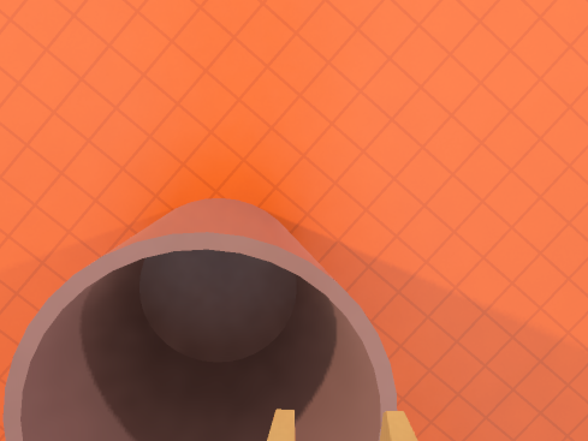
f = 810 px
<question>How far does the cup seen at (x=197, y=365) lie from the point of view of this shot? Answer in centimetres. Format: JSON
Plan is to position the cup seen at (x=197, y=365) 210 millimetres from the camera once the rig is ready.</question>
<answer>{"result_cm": 22}</answer>
